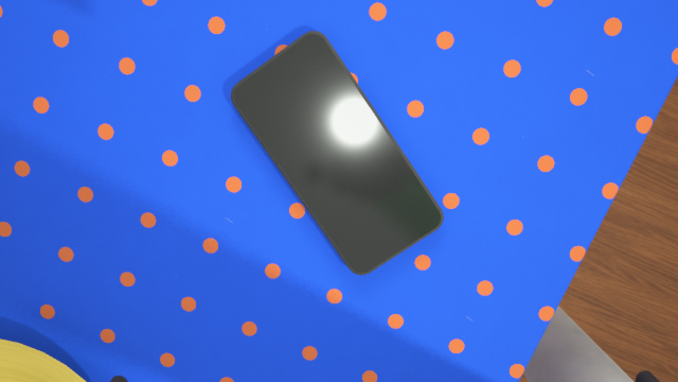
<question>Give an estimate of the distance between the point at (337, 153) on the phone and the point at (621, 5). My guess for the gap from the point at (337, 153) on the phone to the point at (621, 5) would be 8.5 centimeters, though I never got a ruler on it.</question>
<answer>About 19 centimeters</answer>
